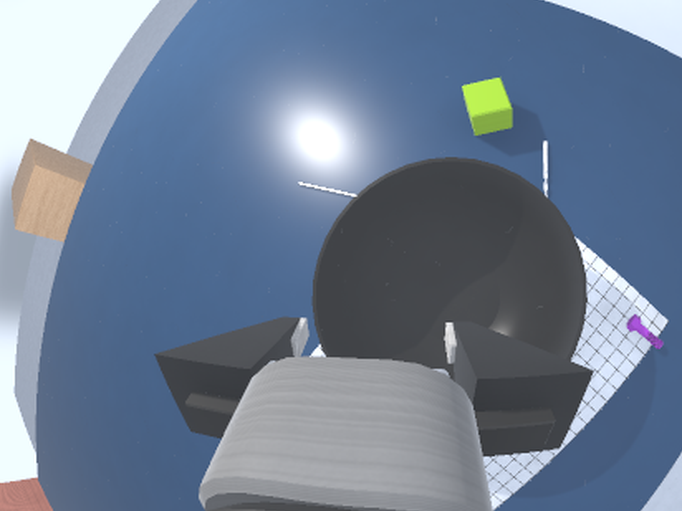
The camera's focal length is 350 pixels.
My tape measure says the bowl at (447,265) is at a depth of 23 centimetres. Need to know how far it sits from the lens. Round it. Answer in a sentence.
The camera sees the bowl at (447,265) at a depth of 23 centimetres.

